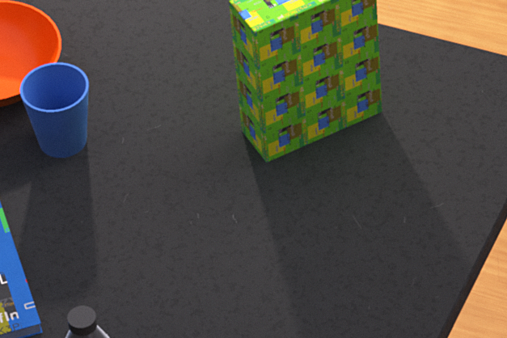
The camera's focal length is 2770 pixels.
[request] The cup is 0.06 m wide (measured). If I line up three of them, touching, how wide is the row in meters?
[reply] 0.18 m
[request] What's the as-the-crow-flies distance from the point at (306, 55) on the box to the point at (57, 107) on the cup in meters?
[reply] 0.27 m
